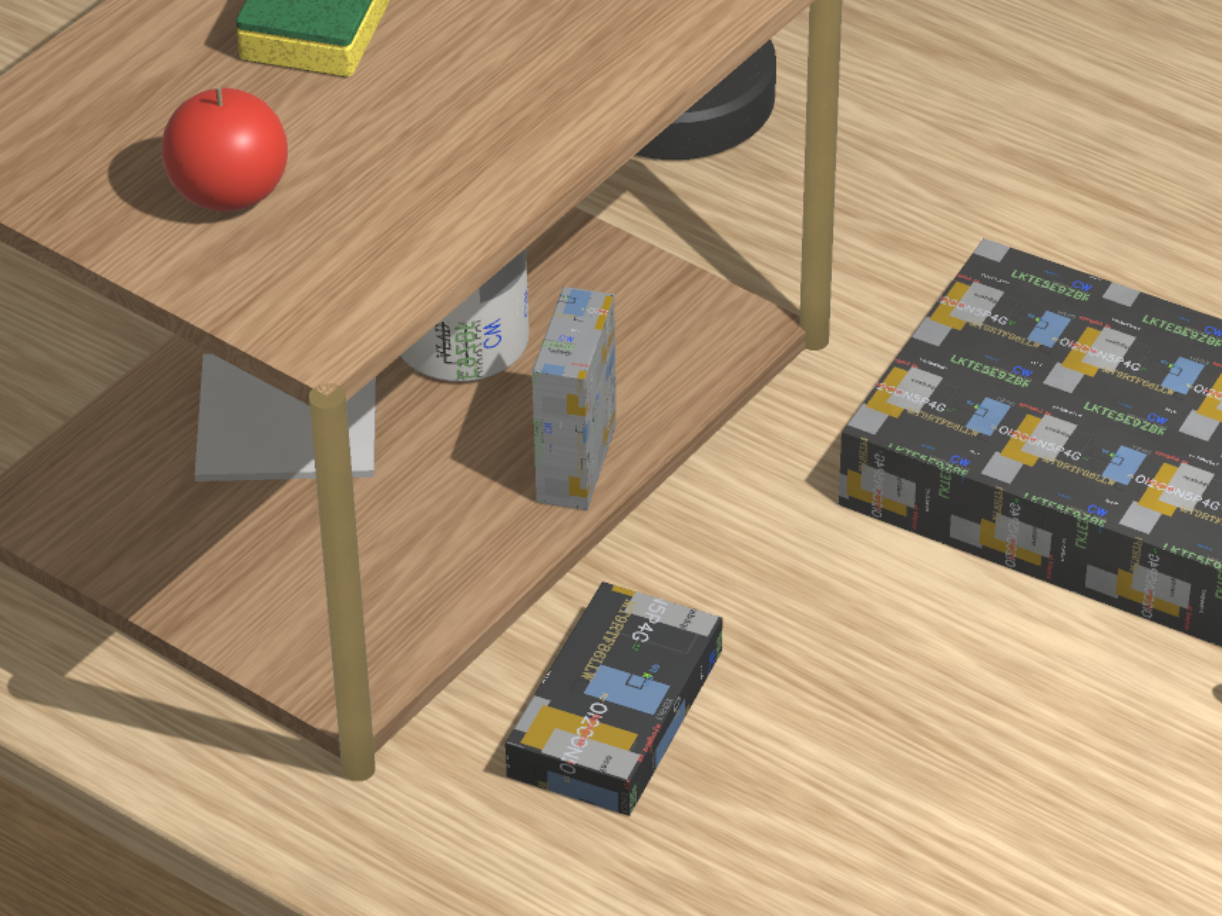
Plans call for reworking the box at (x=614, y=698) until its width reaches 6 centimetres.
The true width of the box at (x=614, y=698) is 7 centimetres.
